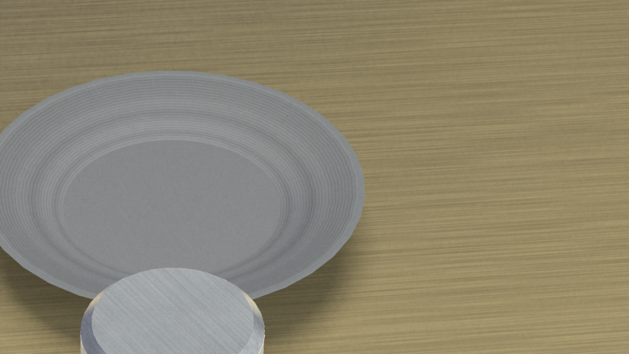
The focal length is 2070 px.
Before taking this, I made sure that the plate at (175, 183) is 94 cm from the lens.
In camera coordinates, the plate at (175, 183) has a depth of 94 cm.
